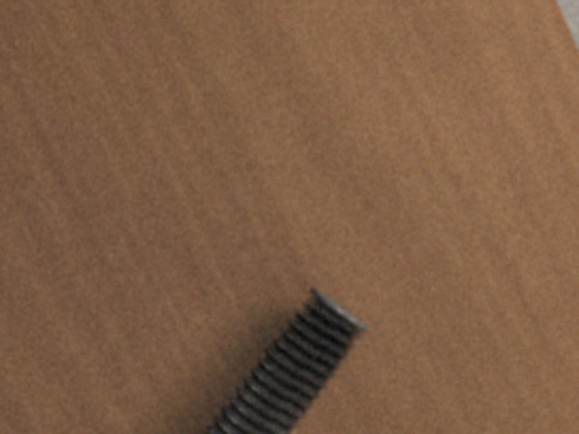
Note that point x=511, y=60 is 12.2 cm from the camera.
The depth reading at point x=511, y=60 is 12.2 cm.
